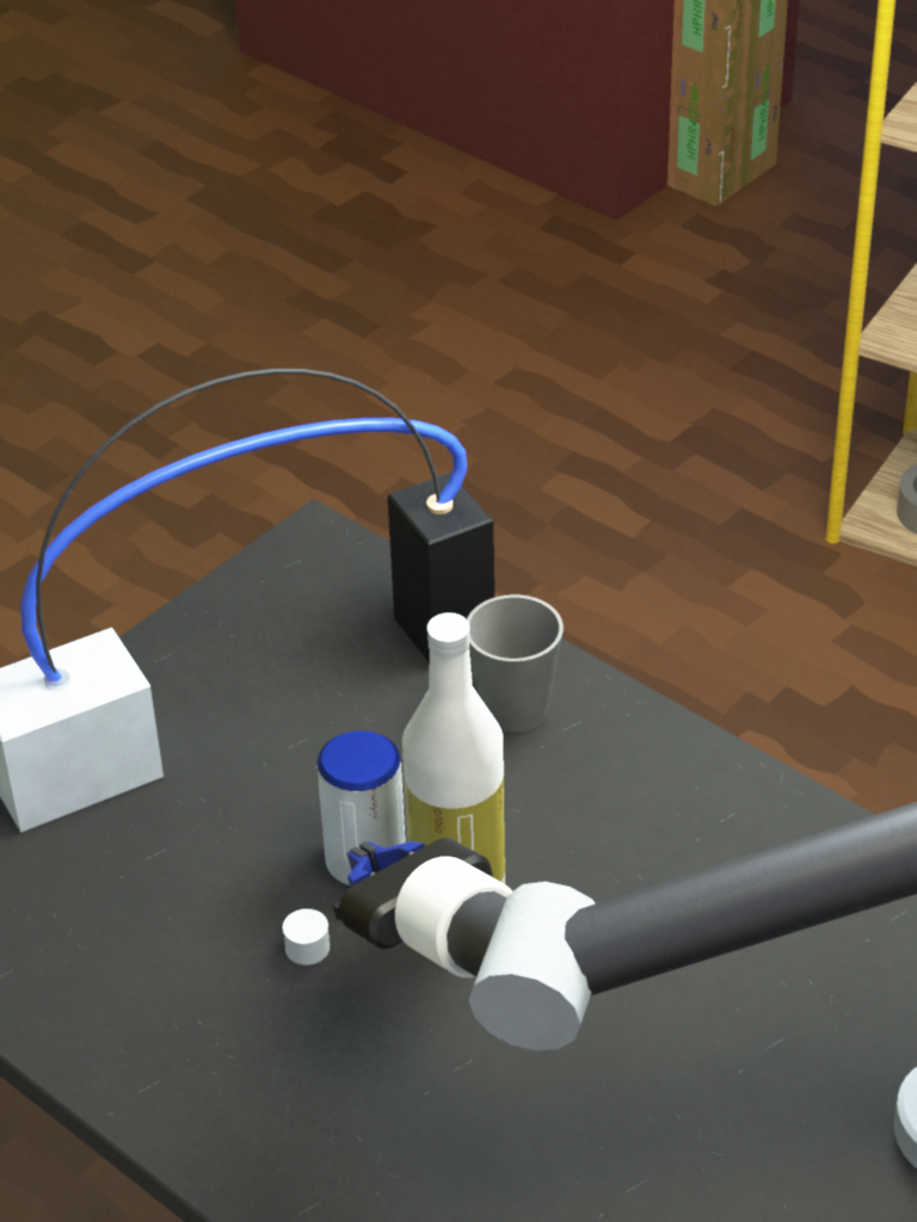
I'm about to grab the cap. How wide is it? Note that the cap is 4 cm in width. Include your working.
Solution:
Real size: about 4.0 cm (as stated)
There's nothing to calculate: the width is 4.0 cm.
